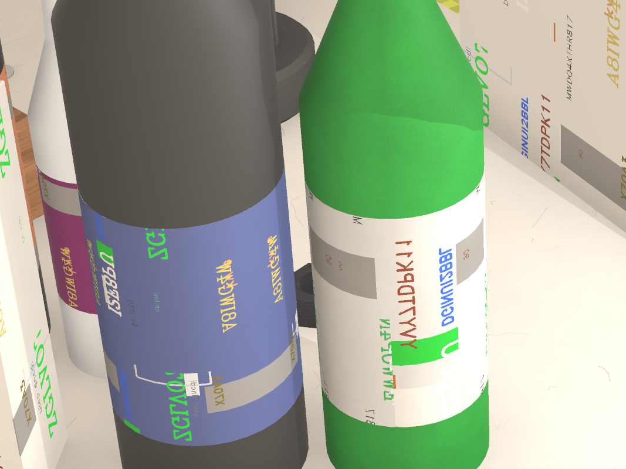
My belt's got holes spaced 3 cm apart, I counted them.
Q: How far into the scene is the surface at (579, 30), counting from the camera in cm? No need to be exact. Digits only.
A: 100
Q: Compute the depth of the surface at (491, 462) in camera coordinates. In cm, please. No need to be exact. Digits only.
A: 89
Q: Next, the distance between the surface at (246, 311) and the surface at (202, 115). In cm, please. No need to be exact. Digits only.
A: 10
